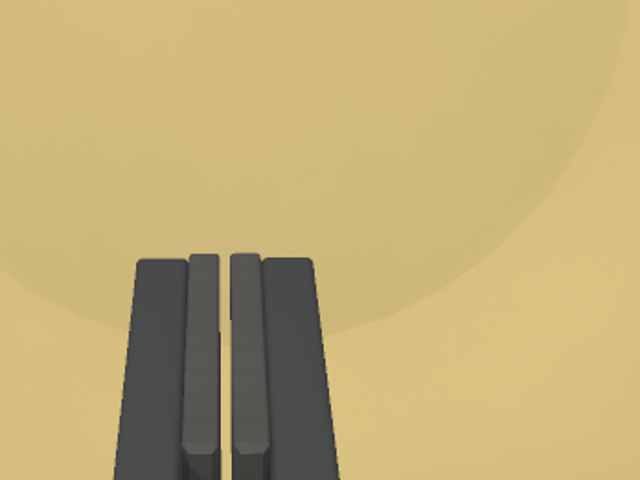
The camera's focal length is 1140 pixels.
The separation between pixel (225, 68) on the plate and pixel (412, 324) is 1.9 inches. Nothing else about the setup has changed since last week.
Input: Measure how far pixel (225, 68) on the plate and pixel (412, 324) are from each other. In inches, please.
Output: I'll go with the given 1.9 inches.
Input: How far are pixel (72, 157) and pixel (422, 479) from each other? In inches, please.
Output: Straight line: 2.8 inches.
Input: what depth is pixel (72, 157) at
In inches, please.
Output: It's 6.4 inches away.
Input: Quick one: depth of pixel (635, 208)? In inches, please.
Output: Depth: 6.6 inches.
